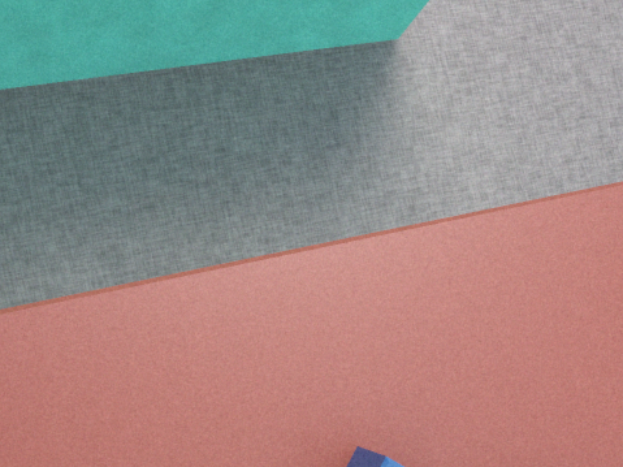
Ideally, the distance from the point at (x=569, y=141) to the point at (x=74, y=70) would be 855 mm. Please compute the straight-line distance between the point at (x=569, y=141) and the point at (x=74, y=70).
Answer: 729 mm
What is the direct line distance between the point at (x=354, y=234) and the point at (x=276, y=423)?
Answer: 778 mm
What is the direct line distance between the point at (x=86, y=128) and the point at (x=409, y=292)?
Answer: 784 mm
